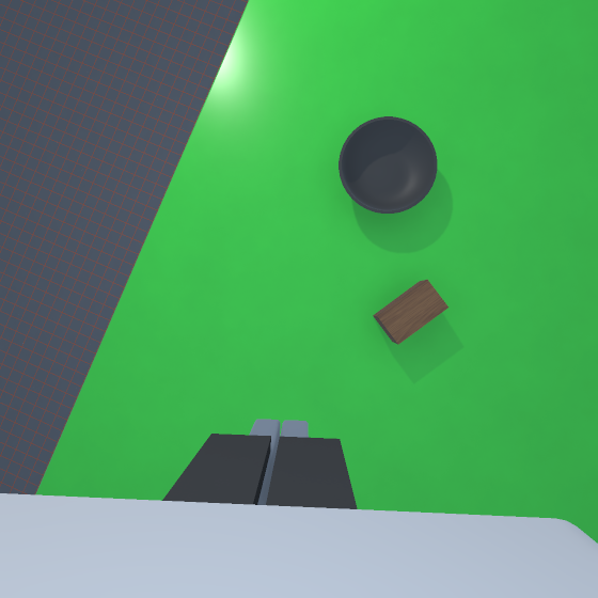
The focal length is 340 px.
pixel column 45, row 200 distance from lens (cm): 130.1
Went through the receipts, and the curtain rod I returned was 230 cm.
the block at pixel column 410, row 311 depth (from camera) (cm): 33.9
